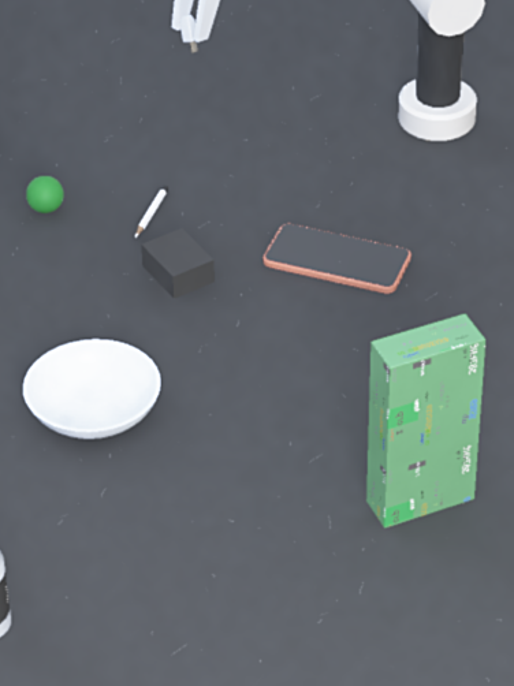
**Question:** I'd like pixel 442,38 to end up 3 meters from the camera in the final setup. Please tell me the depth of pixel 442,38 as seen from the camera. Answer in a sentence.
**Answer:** The camera sees pixel 442,38 at a depth of 2.4 meters.

